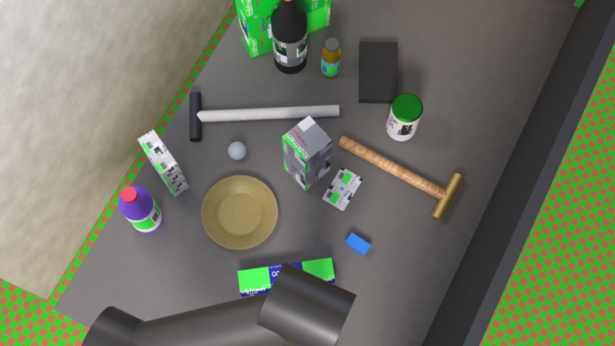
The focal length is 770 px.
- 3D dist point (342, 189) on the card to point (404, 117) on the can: 211 mm
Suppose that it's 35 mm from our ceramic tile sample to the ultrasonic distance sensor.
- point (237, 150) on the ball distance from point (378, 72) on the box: 367 mm
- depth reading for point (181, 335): 1056 mm
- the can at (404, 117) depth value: 1592 mm
